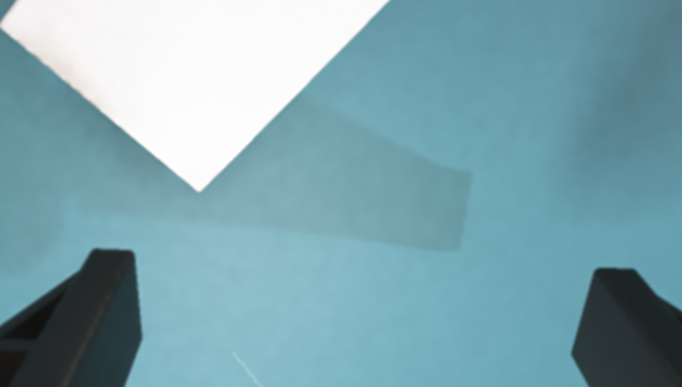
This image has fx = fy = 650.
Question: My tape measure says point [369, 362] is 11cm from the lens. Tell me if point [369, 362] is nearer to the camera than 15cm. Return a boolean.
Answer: true

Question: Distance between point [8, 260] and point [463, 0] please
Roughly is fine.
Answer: 8cm

